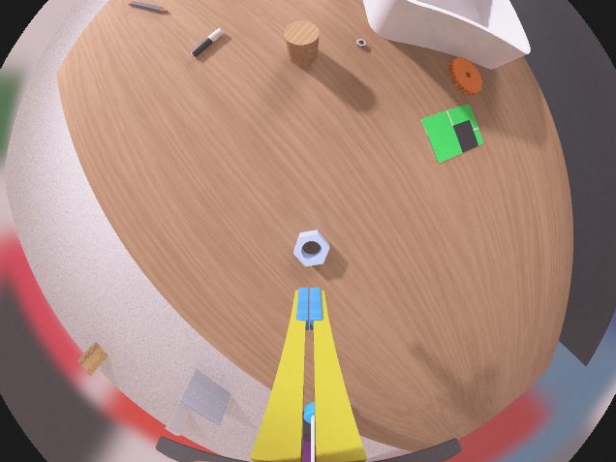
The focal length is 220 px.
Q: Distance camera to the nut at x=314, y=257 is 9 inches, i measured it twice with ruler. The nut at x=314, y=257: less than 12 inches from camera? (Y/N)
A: Y
